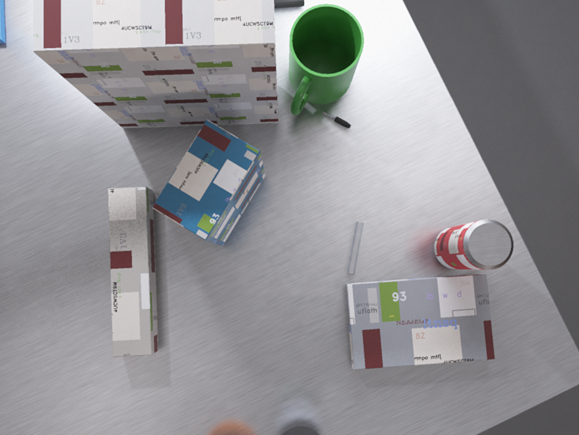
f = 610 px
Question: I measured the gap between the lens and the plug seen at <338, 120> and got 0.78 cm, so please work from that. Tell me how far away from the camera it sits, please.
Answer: That 0.78 cm doesn't fit this picture. I'd estimate 0.78 m.

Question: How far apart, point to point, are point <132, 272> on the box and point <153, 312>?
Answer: 0.06 m

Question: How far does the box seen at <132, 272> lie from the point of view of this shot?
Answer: 0.73 m

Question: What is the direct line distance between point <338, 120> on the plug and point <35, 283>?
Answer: 0.43 m

